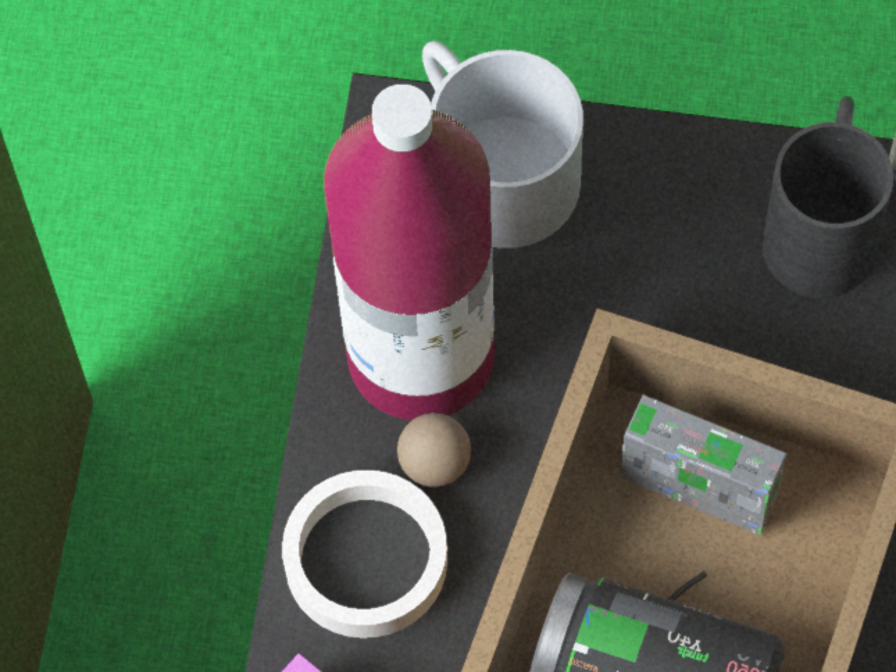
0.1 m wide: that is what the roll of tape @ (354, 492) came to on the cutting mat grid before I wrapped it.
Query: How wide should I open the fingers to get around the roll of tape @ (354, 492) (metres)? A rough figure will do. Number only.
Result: 0.1
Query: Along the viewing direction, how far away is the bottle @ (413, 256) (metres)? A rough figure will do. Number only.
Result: 1.7
